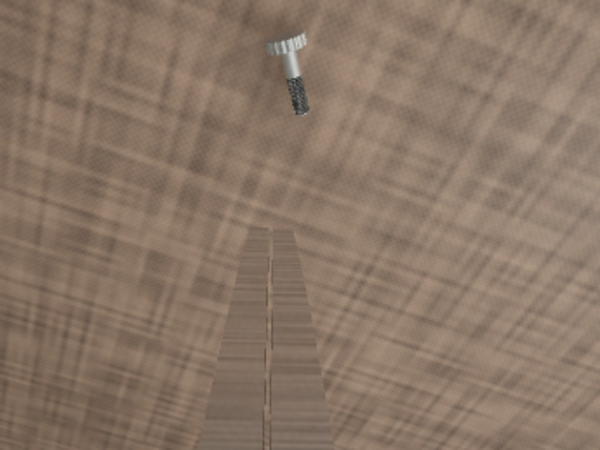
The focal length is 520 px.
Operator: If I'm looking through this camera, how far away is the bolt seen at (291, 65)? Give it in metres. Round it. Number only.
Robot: 0.18
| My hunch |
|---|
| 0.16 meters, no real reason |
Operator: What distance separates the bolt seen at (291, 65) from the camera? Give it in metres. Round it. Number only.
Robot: 0.18
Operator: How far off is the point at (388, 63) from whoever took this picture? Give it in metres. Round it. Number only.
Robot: 0.19
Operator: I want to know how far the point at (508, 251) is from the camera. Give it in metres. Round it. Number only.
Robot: 0.23
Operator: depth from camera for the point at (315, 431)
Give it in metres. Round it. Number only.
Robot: 0.07
